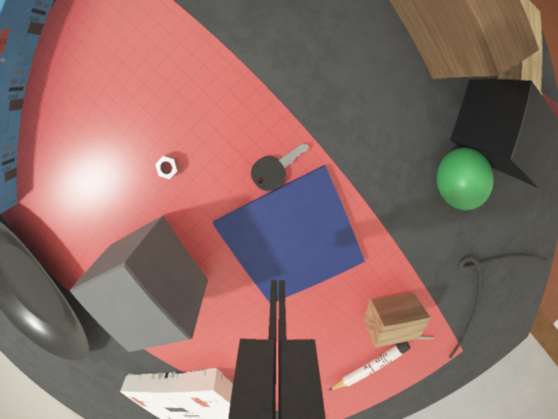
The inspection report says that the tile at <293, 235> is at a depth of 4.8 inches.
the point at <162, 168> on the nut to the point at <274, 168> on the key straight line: 2 inches.
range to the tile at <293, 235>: 4.8 inches.
